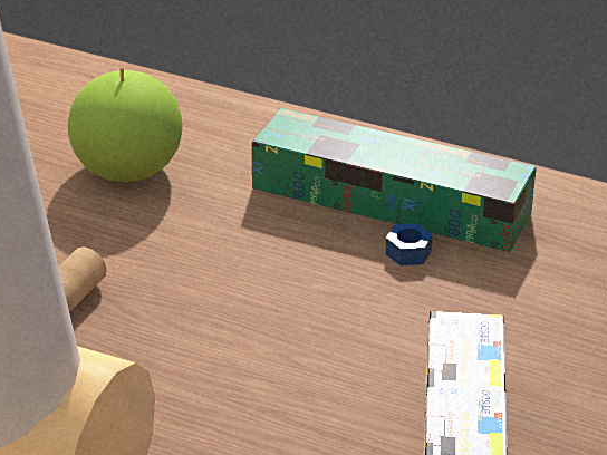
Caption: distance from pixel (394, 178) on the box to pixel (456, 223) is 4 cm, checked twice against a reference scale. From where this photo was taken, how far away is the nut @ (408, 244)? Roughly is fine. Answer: Roughly 89 cm.
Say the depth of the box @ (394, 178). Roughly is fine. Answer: Roughly 91 cm.
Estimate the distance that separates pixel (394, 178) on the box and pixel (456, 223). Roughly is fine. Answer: 4 cm.
